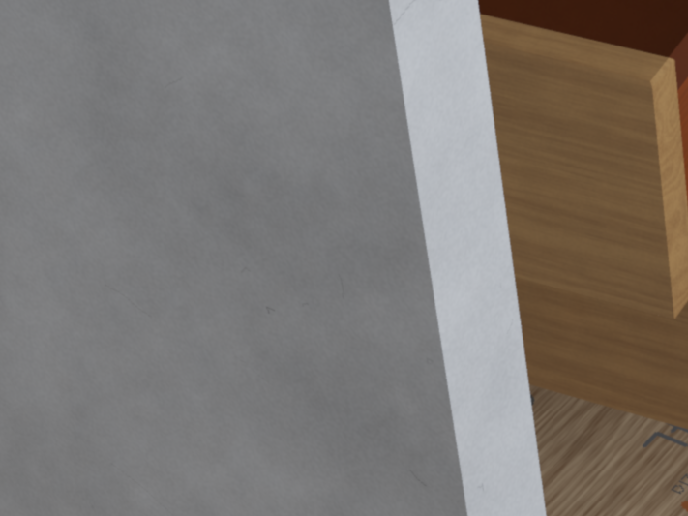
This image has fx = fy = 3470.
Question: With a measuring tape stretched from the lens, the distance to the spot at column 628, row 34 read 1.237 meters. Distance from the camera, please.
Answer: It's 1.237 meters away.

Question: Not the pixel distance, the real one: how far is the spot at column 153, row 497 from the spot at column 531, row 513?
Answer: 0.108 meters

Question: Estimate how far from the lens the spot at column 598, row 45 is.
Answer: That's 1.077 meters.

